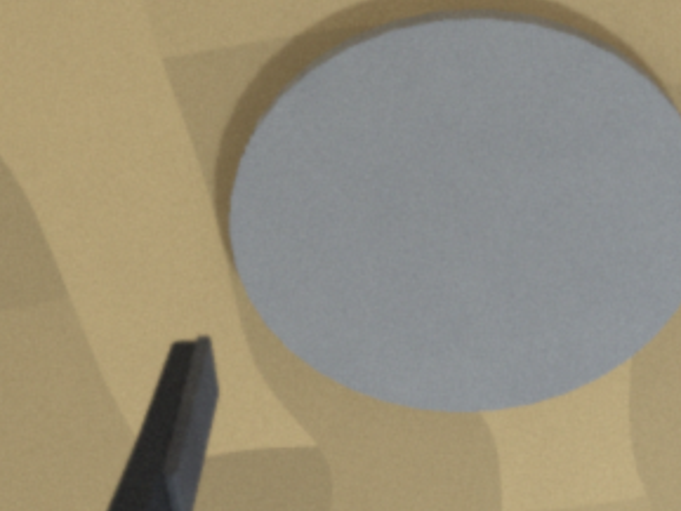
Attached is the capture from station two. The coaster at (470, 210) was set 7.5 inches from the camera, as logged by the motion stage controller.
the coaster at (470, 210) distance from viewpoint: 7.5 inches
